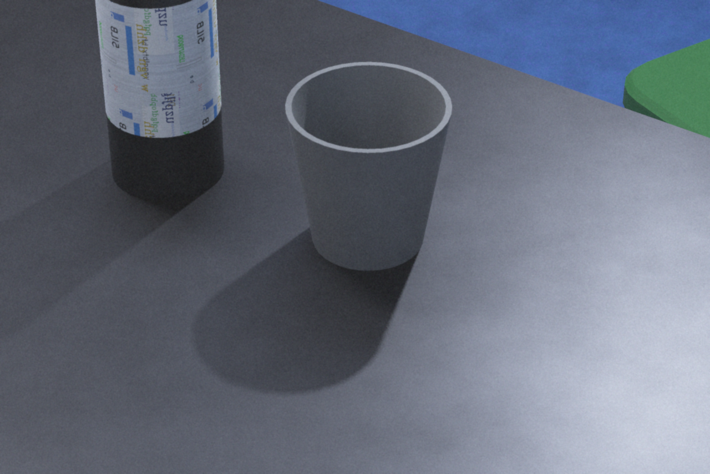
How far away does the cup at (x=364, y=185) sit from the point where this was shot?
88cm

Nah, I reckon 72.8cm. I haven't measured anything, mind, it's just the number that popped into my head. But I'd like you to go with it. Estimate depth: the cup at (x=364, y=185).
88cm

